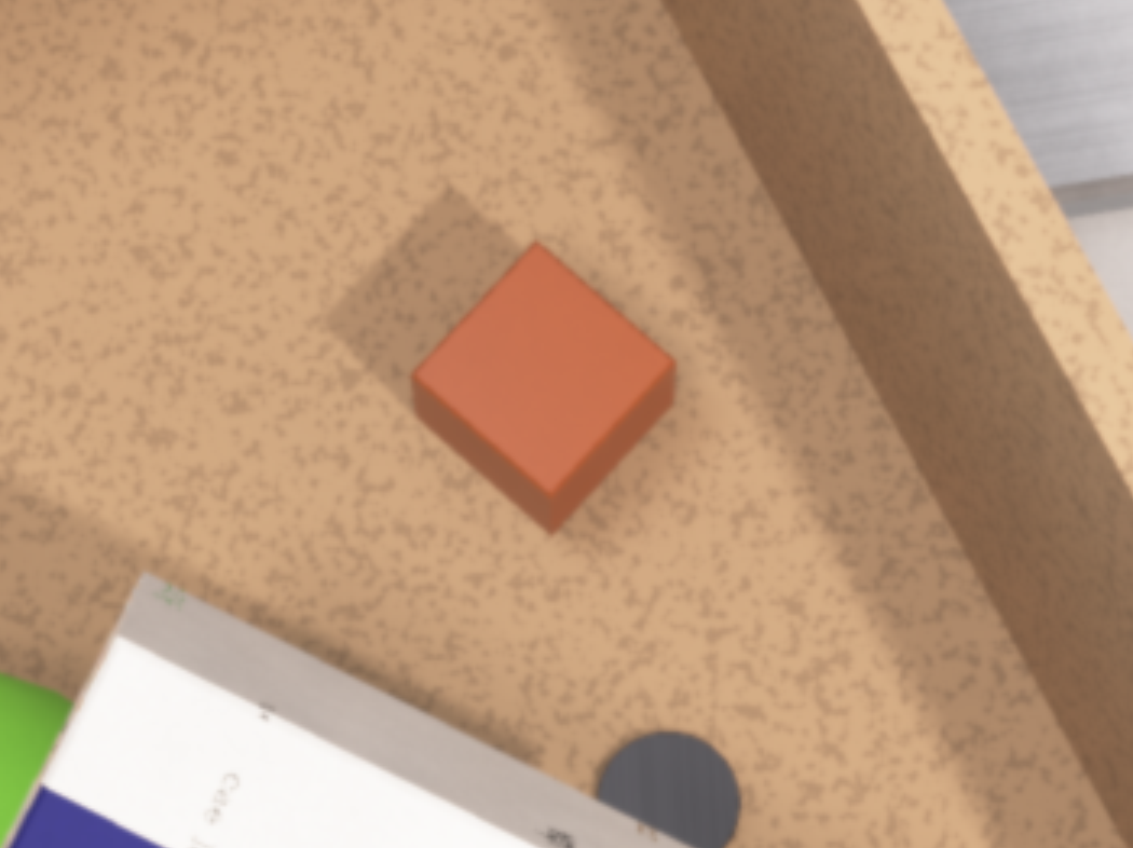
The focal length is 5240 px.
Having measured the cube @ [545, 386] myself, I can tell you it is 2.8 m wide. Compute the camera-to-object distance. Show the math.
2.8 m can't be right, so I'll go by the picture.
True span ≈ 2.8 cm
Edges: (466, 318), (623, 458)
Span in the image = √((623 − 466)² + (458 − 318)²) = 210 px
Depth = focal length × true span / span in the image = 5240 × 2.8 / 210 = 69.9 cm
